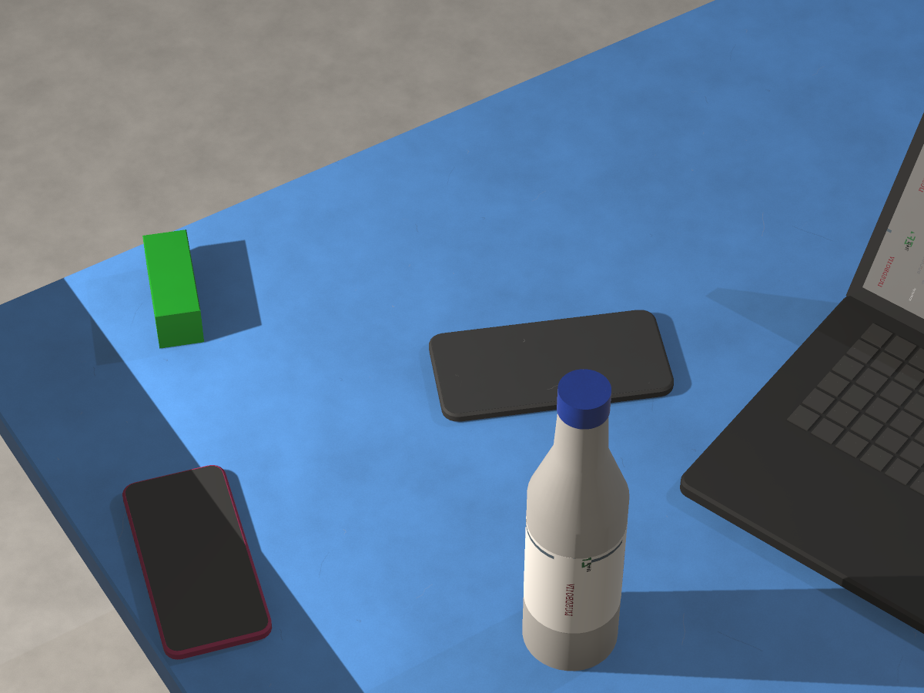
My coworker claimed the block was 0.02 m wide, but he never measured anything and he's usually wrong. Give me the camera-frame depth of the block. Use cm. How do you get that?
True size: about 3.1 cm
Edges: (151, 292), (195, 285)
Apparent size = sqrt((195 - 151)^2 + (292 - 285)^2) = 45 px
Focal length: about 2390 px
Depth = focal length * true size / apparent size = 2390 * 3.1 / 45 = 164.6 cm
